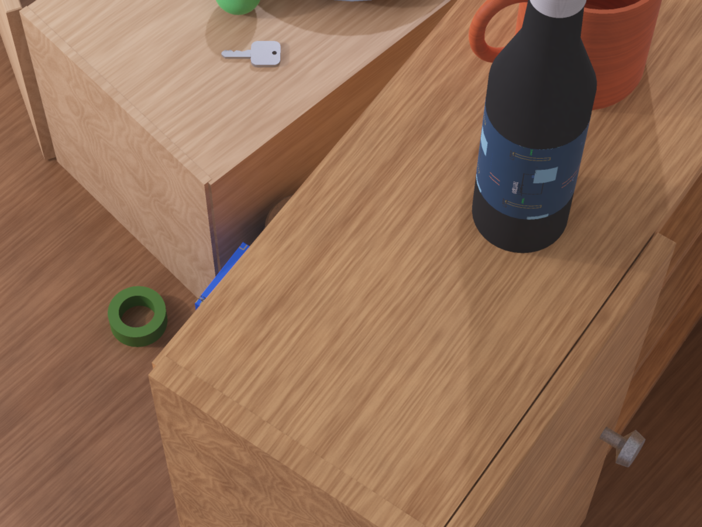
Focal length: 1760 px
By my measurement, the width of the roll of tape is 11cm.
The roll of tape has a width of 11cm.
